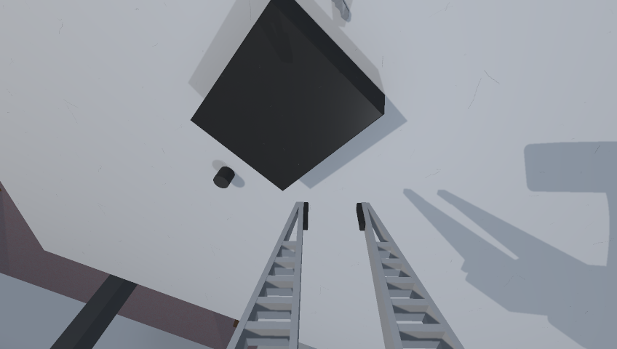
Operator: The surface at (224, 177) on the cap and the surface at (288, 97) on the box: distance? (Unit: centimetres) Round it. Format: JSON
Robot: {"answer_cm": 12}
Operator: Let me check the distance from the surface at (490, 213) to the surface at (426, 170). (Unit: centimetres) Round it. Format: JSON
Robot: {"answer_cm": 7}
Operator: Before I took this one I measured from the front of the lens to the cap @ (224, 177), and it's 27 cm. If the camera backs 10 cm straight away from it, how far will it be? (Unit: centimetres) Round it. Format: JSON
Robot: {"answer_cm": 37}
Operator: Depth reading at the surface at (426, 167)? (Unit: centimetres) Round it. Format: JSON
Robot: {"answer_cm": 23}
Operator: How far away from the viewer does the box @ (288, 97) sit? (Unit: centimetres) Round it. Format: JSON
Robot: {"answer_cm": 19}
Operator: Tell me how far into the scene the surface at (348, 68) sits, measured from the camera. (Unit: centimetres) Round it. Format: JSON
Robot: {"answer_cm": 18}
